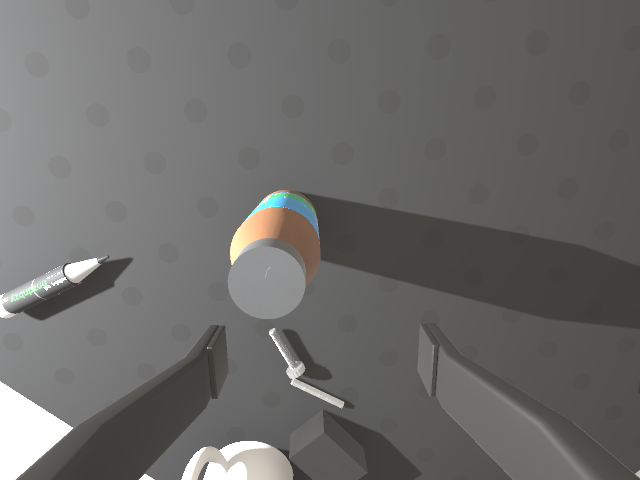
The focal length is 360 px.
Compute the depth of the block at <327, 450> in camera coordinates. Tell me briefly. 11 inches from the camera.
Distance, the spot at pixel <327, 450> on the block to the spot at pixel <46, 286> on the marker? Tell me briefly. ~9.3 inches
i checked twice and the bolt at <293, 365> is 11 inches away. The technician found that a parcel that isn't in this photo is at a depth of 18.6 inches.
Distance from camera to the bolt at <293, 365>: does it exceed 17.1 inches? No.
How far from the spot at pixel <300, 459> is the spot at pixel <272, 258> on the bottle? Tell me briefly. 8.6 inches
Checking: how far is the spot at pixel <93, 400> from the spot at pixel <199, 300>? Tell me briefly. It comes to 4.9 inches.
